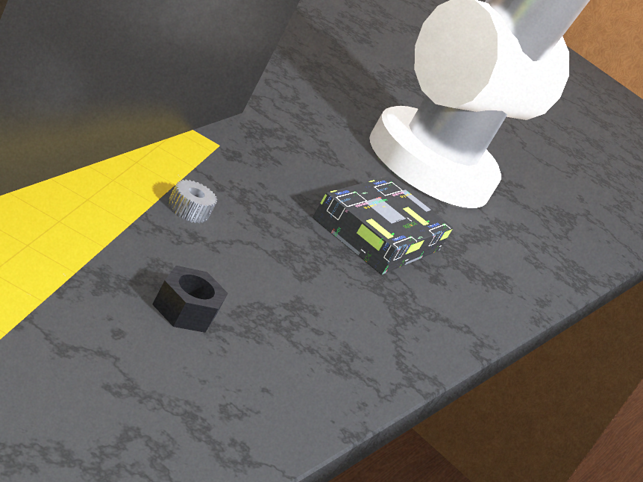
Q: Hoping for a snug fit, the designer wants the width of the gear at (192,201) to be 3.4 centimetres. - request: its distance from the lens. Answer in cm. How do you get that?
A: Actual span ≈ 3.2 cm
Edge pixels: (172, 191), (211, 210)
Span in the image = √((211 - 172)² + (210 - 191)²) = 43 px
Focal length ≈ 1100 px
Distance from the camera = focal length × actual span / span in the image = 1100 × 3.2 / 43 = 81.9 cm
